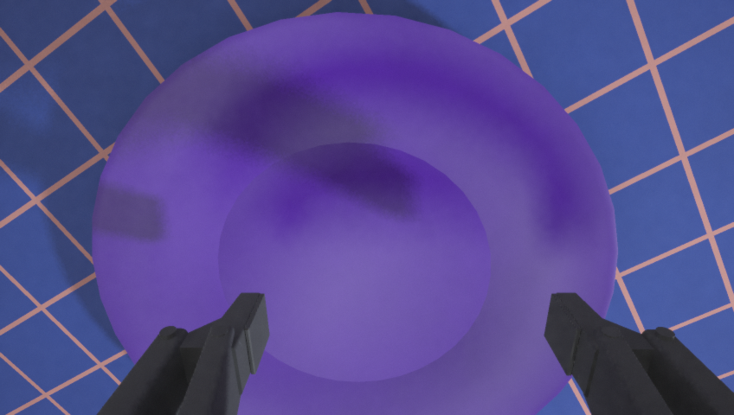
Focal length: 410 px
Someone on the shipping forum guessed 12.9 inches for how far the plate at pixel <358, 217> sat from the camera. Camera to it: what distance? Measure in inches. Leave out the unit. 6.8
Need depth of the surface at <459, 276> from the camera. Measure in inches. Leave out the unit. 7.2
